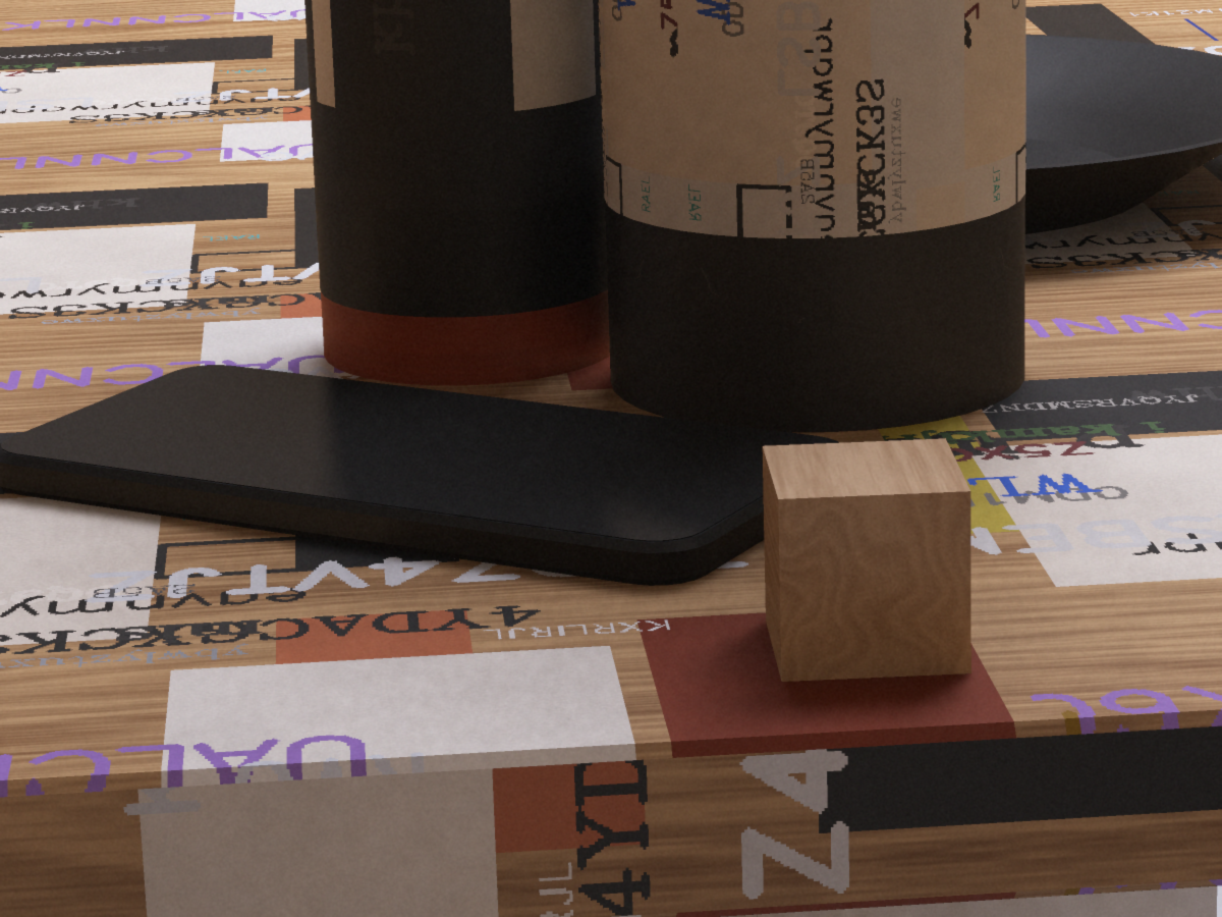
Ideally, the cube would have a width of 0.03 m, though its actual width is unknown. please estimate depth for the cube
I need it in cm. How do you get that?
True size ≈ 3.5 cm
Opposite edges: (764, 564), (969, 555)
Size in pixels = √((969 - 764)² + (564 - 555)²) = 205 px
Focal length ≈ 3660 px
Distance from the camera = focal length × true size / size in pixels = 3660 × 3.5 / 205 = 62.5 cm
